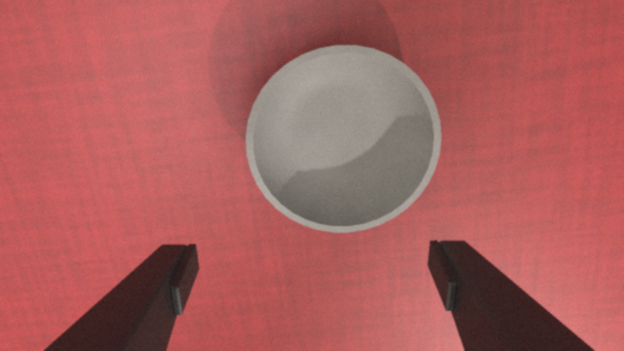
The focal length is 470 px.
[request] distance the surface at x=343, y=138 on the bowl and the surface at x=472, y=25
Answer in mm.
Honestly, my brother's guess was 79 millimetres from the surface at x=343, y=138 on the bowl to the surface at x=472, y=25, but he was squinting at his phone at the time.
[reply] 71
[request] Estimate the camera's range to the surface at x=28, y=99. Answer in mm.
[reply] 206
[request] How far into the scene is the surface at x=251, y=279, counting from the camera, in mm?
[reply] 239
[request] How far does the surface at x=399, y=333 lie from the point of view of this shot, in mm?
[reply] 252
